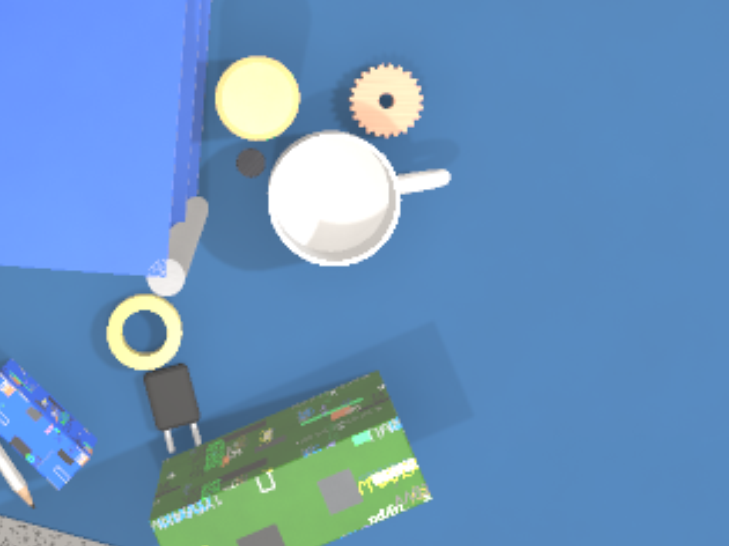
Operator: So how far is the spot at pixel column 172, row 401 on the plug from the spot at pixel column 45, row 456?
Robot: 0.11 m.
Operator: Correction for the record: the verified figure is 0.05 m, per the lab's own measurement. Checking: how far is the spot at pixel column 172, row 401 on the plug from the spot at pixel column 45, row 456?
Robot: 0.05 m.
